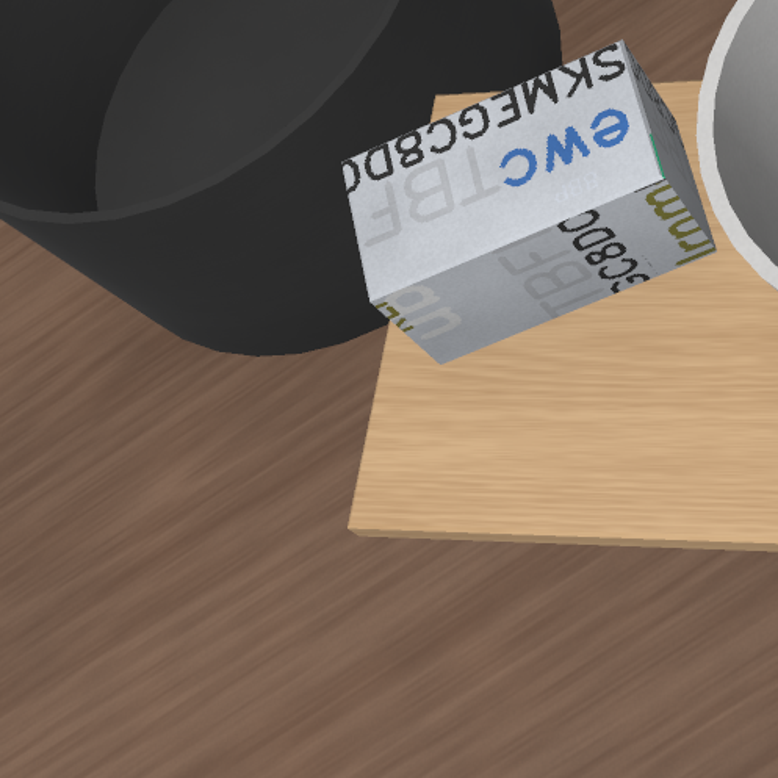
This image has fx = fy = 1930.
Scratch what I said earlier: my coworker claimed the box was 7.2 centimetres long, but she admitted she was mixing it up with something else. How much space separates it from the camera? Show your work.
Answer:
Real size ≈ 7.8 cm
Opposite edges: (364, 270), (681, 141)
Size in the image = √((681 − 364)² + (270 − 141)²) = 342 px
Depth = focal length × real size / size in the image = 1930 × 7.8 / 342 = 44.0 cm
